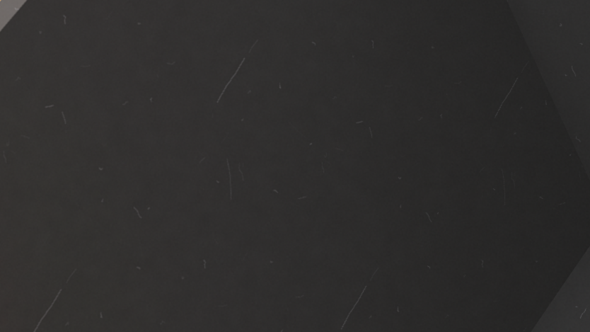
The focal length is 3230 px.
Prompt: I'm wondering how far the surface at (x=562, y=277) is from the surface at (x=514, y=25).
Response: about 8.2 cm

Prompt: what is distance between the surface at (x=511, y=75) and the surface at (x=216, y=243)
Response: about 13.1 cm

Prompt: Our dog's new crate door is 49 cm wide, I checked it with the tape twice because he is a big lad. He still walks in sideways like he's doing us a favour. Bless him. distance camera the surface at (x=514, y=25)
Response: about 93.2 cm

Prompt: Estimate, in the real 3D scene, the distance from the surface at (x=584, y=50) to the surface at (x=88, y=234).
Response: about 18.6 cm

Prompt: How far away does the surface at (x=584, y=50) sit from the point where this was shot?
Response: about 92.4 cm

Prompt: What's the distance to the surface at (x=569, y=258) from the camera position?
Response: about 96.5 cm

